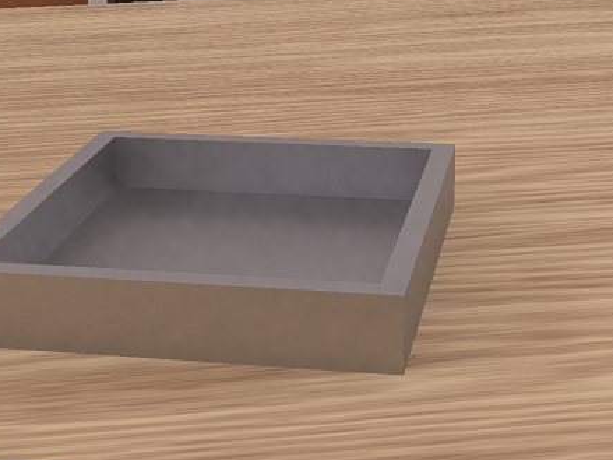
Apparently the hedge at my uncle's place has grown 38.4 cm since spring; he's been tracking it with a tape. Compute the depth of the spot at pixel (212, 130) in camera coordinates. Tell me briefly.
Somewhere near 46.4 cm.
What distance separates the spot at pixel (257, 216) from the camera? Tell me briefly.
Close to 37.7 cm.
